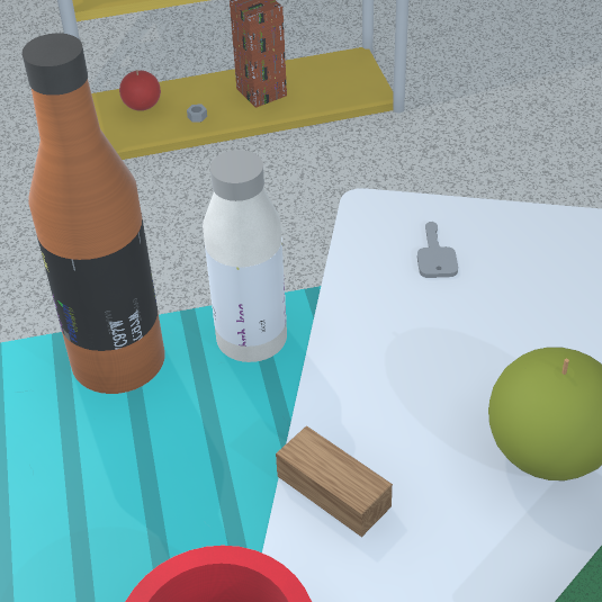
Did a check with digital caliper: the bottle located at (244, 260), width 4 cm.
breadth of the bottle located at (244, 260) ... 4 cm
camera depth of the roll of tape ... 53 cm
